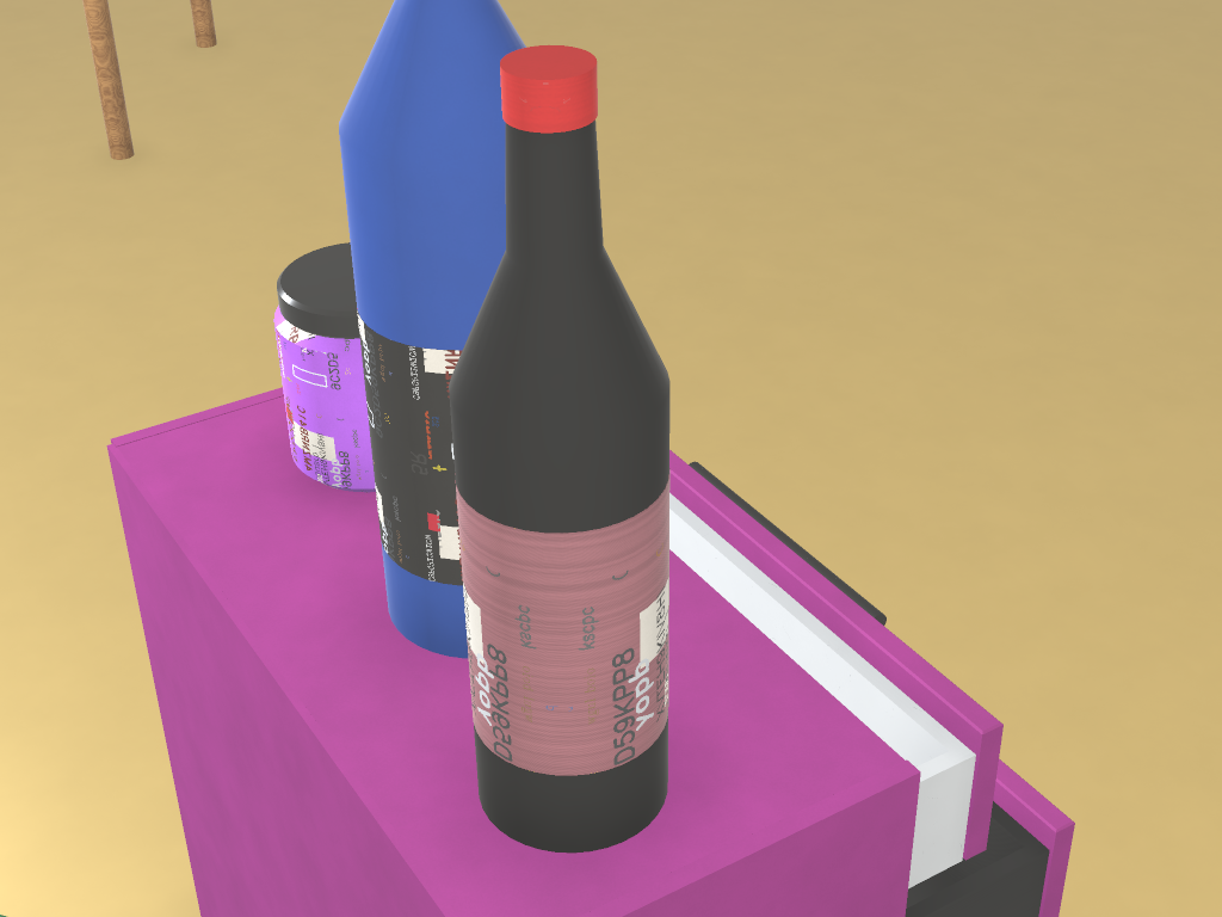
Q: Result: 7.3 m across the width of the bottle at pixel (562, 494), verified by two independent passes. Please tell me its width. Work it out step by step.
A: 7.3 m can't be right, so I'll go by the picture.
Depth: about 60.8 cm
Endpoints: (454, 448), (668, 448)
Span in pixels = 668 - 454 = 214 px
Focal length: about 1780 px
Actual span = depth * span in pixels / focal length = 60.8 * 214 / 1780 = 7.3 cm
